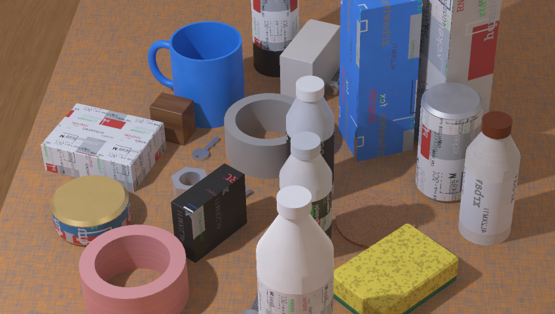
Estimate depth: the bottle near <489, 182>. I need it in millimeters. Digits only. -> 1196
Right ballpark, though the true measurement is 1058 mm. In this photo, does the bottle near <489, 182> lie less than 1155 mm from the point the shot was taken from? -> yes
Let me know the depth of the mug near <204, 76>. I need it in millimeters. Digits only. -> 1215
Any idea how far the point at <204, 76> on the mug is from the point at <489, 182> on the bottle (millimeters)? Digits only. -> 328
